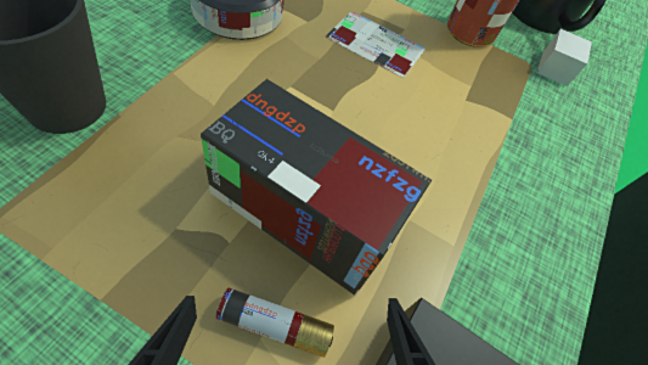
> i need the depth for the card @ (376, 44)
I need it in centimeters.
Roughly 38.8 cm from the viewpoint.
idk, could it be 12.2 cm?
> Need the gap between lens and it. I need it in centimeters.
It's 38.8 cm away.
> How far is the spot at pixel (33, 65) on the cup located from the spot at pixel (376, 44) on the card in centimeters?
About 27.9 cm, straight-line.
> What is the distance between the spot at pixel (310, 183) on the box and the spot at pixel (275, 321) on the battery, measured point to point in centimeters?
Approximately 7.9 cm.
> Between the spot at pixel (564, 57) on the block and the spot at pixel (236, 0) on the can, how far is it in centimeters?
That's roughly 30.8 cm.
